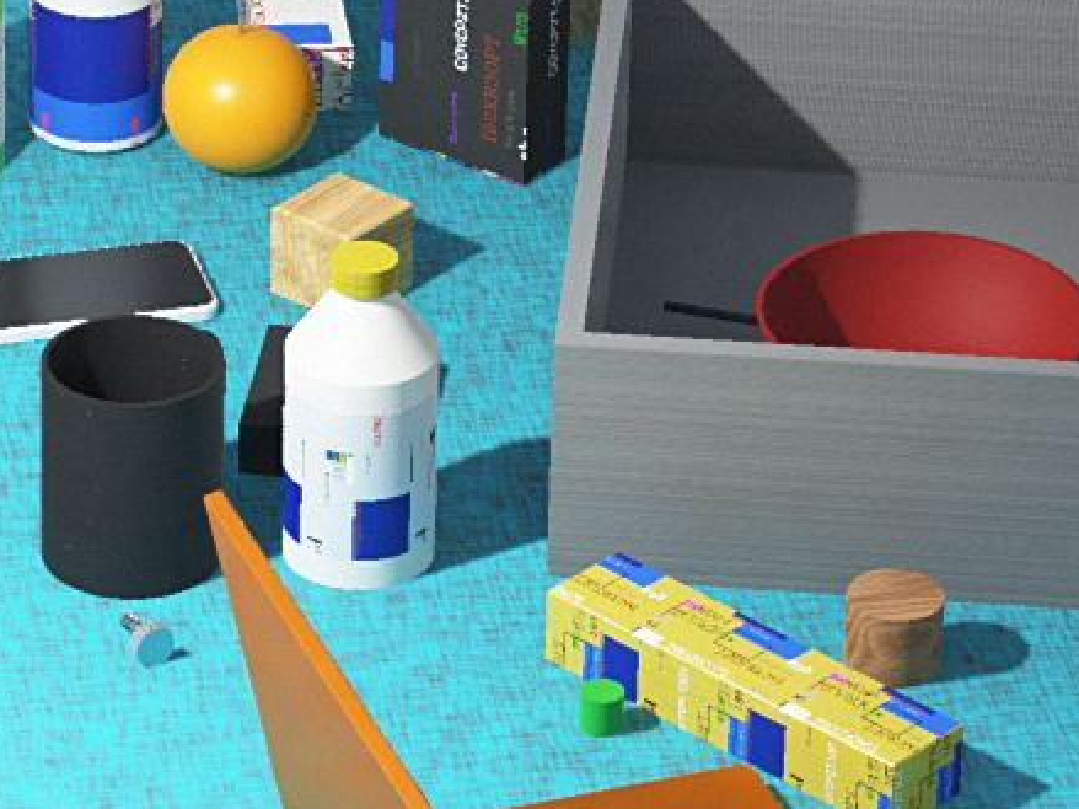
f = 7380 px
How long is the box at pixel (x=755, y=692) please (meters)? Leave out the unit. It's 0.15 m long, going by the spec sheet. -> 0.15
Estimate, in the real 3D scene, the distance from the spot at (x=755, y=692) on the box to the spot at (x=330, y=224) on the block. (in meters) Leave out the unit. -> 0.31
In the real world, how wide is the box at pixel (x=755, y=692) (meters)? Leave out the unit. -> 0.04
